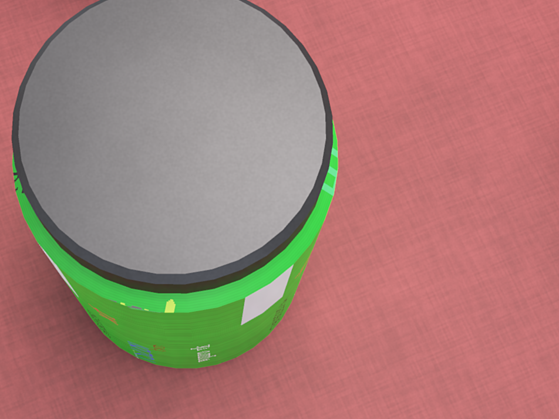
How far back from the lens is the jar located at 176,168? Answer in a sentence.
That's 23.1 cm.
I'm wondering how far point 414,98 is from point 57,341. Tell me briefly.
Around 16.6 cm.
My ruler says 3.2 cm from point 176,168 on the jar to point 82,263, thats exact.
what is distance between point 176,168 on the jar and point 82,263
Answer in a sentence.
It's 3.2 cm, as stated.
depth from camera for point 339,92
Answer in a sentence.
That's 39 cm.
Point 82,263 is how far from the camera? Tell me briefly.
23.3 cm.
